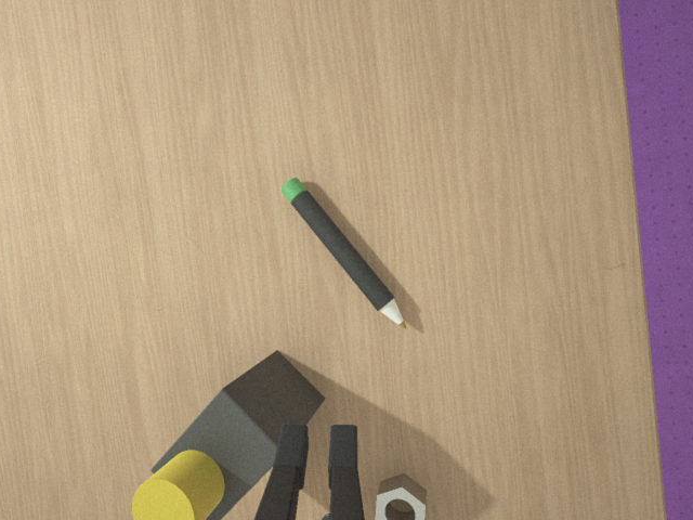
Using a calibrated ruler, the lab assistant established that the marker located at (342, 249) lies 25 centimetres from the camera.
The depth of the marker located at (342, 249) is 25 centimetres.
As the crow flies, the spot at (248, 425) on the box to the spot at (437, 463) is 12 centimetres.
